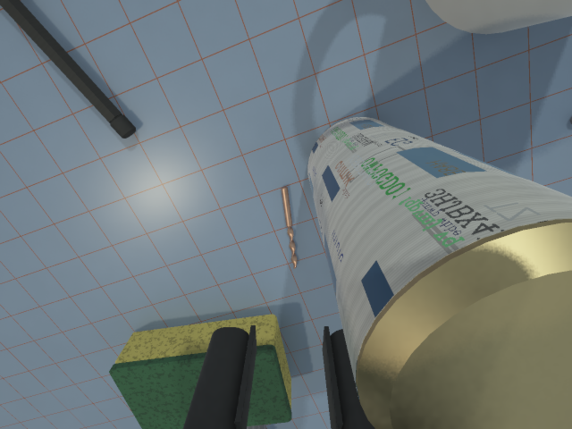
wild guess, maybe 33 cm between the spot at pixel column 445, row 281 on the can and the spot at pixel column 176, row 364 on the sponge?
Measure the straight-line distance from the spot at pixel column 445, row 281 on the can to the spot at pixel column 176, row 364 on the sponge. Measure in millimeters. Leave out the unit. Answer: 189
